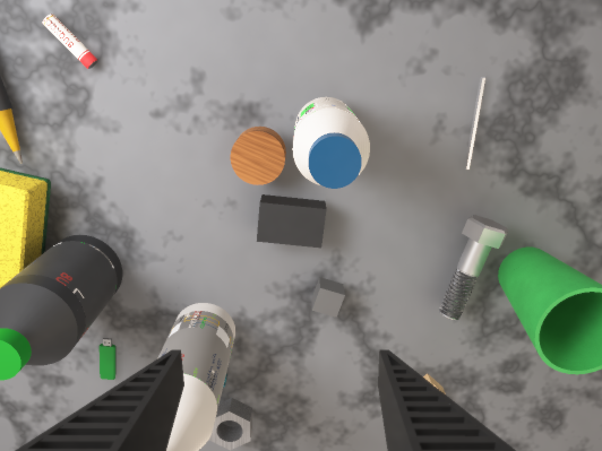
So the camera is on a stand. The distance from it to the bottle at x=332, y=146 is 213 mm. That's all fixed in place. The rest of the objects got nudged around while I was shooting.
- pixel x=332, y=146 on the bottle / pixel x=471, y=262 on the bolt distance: 147 mm.
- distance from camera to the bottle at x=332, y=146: 213 mm.
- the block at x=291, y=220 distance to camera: 307 mm.
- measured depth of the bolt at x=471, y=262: 315 mm.
